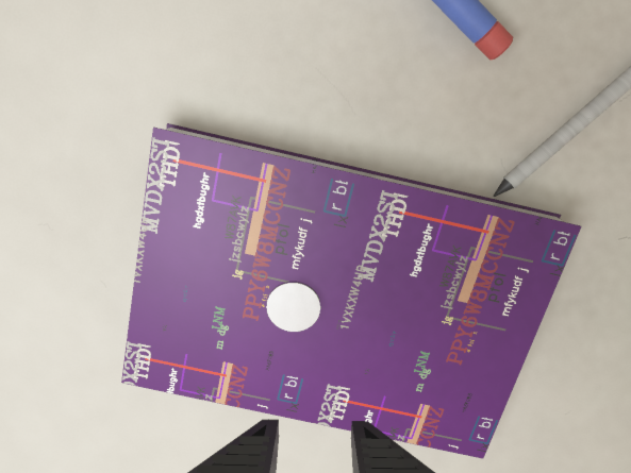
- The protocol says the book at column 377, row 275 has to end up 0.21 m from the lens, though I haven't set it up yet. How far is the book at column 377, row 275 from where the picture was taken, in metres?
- 0.227 m
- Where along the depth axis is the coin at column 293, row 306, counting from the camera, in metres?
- 0.23 m
